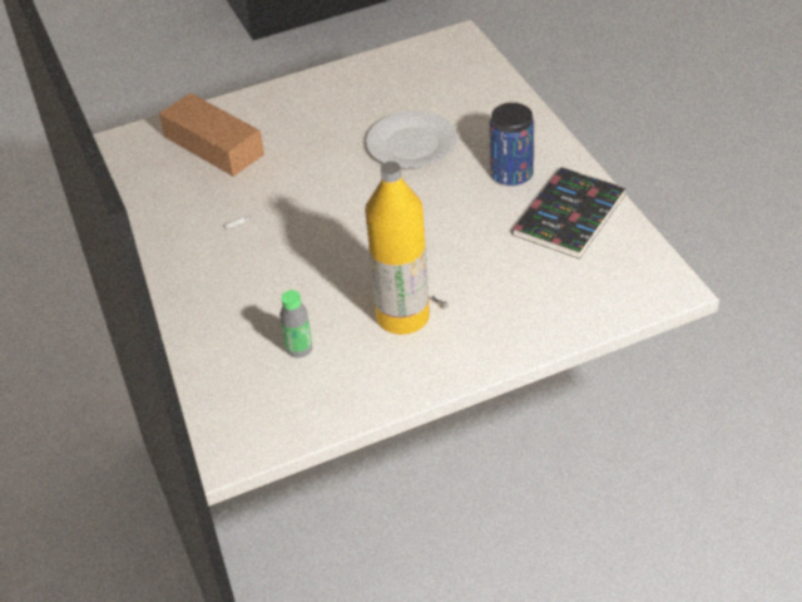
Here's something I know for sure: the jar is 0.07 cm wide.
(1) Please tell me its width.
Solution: Roughly 0.07 m. The 0.07 cm figure must have the wrong number or unit.
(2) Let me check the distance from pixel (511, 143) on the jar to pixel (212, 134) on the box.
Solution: They're about 0.56 m apart.
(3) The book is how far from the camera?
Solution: The camera is 2.27 m from the book.
